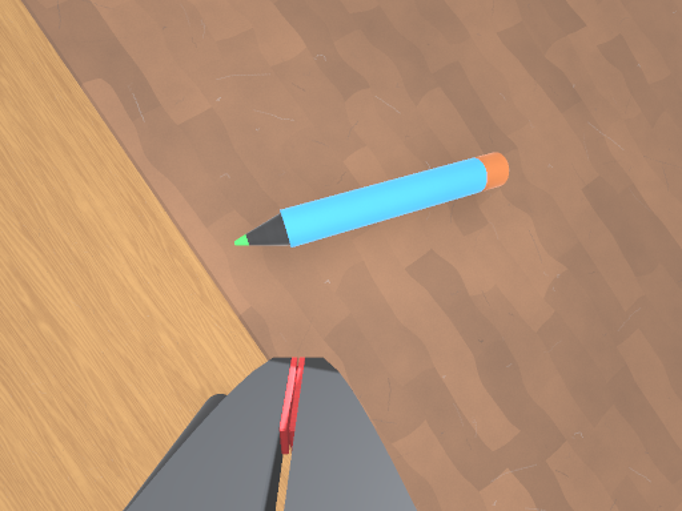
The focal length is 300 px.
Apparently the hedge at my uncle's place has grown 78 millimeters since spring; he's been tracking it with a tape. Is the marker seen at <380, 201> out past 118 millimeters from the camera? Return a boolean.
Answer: true
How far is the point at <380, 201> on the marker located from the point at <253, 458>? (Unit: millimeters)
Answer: 108 millimeters
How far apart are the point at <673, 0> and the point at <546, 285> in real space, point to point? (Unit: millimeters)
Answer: 226 millimeters
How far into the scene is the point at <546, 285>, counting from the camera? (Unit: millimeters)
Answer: 172 millimeters
